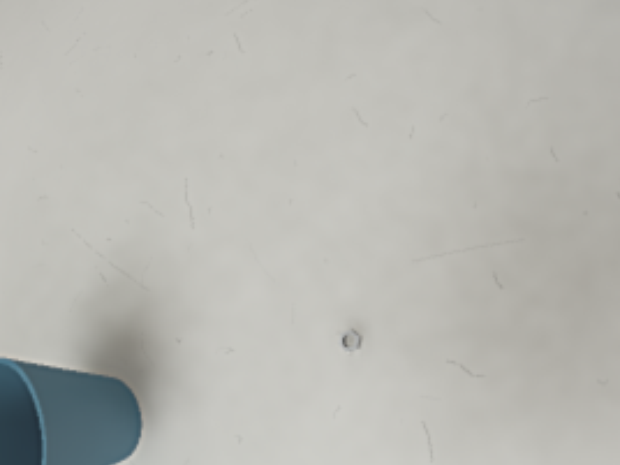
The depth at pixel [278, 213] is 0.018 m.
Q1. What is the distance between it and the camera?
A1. It looks closer to 0.276 m, so I'd double-check that 0.018 m.

